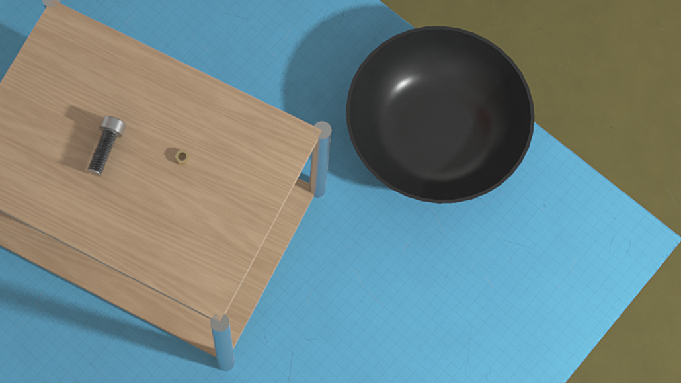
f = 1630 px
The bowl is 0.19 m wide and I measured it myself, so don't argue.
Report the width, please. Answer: 0.19 m.
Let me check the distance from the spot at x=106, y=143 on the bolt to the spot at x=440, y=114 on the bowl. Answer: 0.4 m.
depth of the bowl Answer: 1.71 m.
